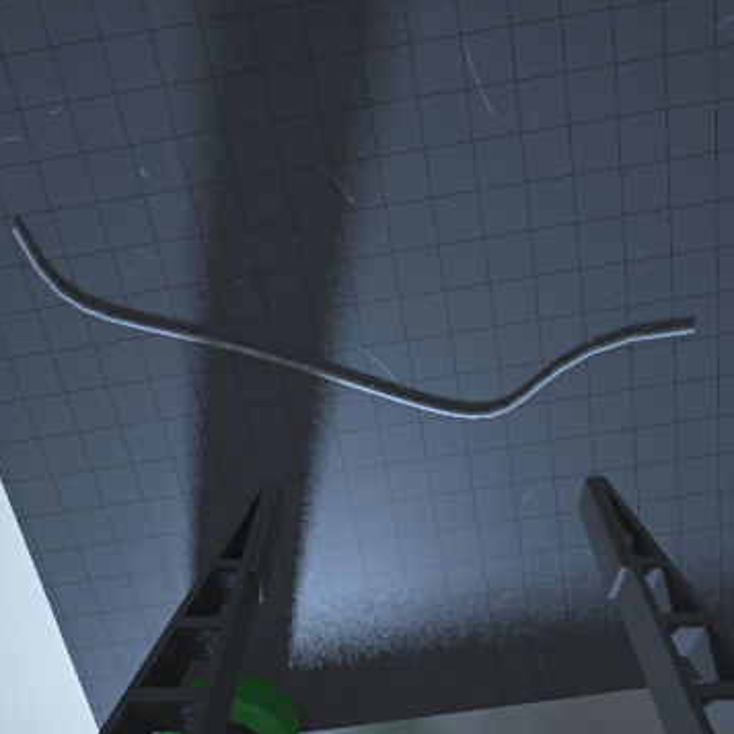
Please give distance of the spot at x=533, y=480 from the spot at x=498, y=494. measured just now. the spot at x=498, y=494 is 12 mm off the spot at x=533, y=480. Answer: The stated value is 12 mm.
